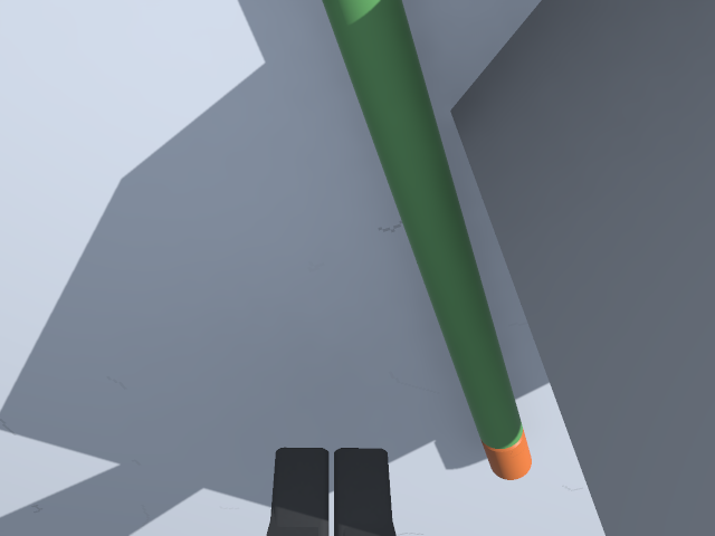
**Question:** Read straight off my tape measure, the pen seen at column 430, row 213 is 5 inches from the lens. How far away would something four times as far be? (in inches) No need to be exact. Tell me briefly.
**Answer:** That would be 20 inches.

